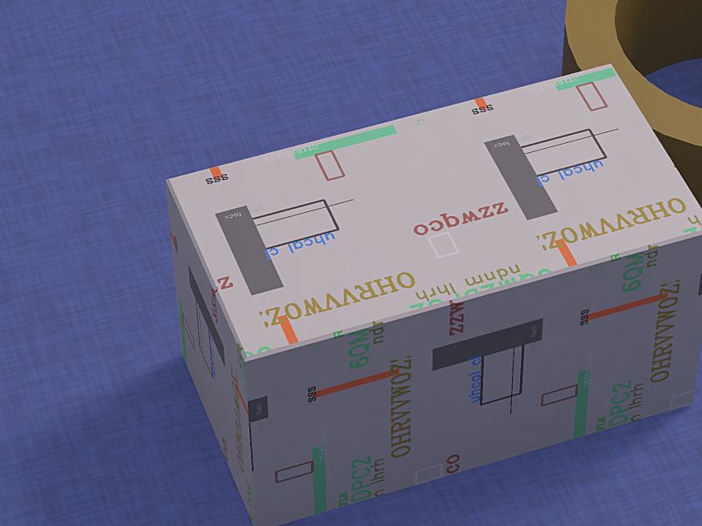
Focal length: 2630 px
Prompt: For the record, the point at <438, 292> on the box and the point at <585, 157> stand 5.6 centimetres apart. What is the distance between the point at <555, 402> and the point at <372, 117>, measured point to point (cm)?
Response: 12.6 centimetres

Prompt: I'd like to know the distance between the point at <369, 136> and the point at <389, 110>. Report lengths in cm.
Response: 9.9 centimetres

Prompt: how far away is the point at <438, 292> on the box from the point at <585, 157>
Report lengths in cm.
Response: 5.6 centimetres

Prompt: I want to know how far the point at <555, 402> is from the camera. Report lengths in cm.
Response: 63.5 centimetres

